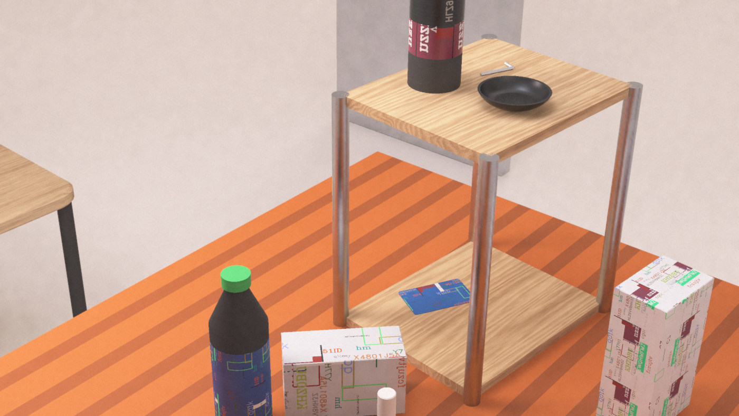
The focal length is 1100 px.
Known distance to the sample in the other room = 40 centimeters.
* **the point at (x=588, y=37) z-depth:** 399.6 centimeters
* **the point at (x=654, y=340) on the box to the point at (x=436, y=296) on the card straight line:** 34.2 centimeters
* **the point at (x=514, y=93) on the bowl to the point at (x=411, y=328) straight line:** 31.7 centimeters
